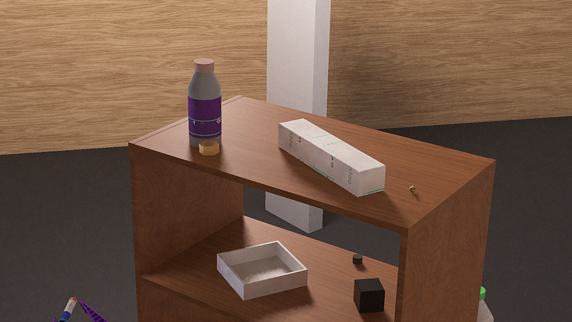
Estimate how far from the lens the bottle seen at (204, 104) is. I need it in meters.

1.35 meters.

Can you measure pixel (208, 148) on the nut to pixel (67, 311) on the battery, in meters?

0.31 meters.

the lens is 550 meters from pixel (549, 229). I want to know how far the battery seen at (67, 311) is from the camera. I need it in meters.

1.3 meters.

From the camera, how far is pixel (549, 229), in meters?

About 4.12 meters, going by the photo. Is 550 meters a typo?

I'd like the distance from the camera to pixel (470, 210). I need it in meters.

1.32 meters.

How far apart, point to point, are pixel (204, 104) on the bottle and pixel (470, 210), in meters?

0.41 meters.

